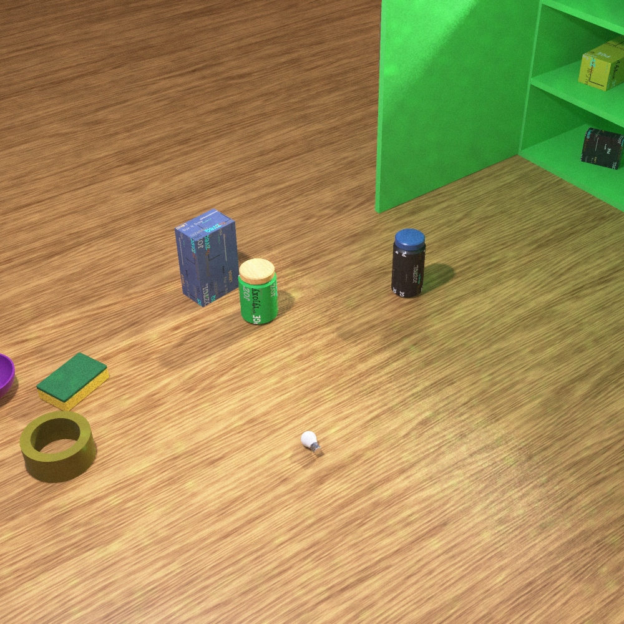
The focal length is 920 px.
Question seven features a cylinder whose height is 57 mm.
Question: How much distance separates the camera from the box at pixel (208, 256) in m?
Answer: 1.69

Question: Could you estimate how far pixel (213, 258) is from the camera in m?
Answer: 1.7

